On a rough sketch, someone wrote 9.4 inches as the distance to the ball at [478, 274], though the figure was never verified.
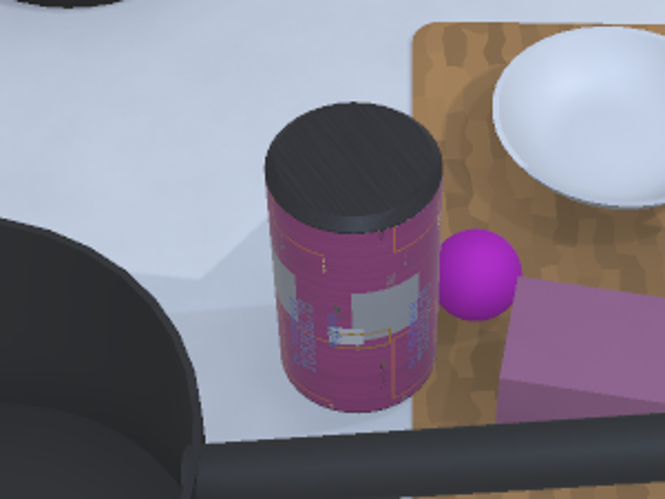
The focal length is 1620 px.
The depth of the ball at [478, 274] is 26.4 inches.
